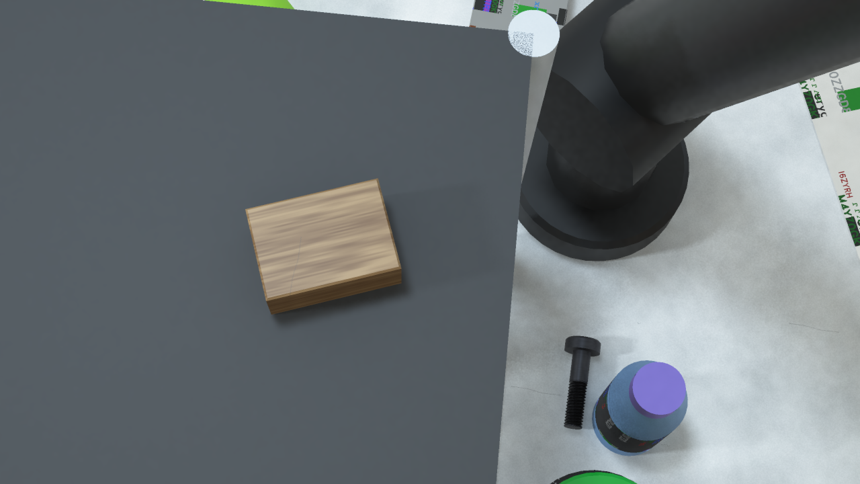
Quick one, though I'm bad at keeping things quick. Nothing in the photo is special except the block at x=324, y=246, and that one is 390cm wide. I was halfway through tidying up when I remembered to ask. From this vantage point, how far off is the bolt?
approximately 83.1cm
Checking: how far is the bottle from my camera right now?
approximately 73.9cm
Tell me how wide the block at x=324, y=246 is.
It looks closer to 5.2cm, so I'd double-check that 390cm.
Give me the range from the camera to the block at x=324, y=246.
approximately 50.2cm
